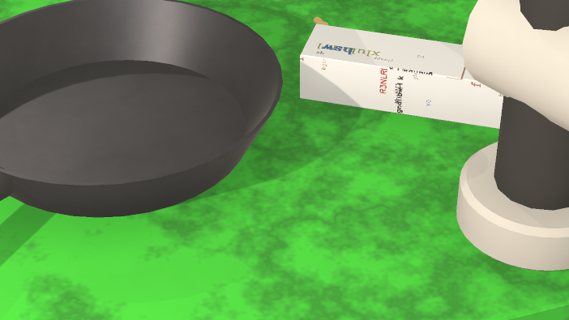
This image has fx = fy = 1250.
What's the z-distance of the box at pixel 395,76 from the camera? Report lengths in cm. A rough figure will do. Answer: Looks like 91 centimetres.
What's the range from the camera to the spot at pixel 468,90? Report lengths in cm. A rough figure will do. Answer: 90 centimetres.
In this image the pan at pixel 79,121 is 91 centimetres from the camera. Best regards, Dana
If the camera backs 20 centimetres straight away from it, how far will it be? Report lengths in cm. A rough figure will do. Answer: Going by the figure you gave, it's 111 centimetres.
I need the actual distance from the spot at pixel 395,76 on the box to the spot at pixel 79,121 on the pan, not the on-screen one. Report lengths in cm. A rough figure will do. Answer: It comes to 23 centimetres.
